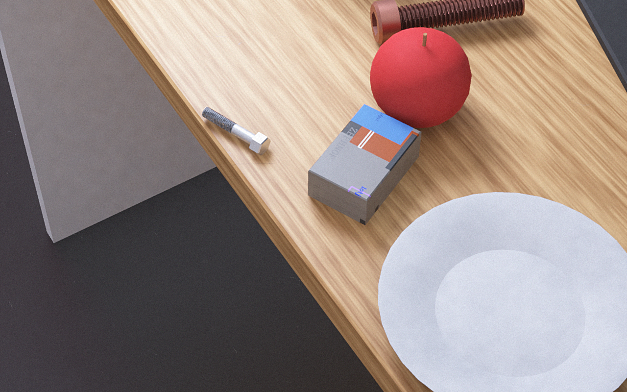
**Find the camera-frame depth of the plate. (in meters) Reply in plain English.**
0.82m.

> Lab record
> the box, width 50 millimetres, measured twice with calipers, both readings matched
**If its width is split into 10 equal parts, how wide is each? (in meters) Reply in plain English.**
That comes to 0.005m.

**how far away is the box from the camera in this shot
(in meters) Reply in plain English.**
The camera is 0.859m from the box.

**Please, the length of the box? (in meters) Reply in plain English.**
It's 0.074m long.

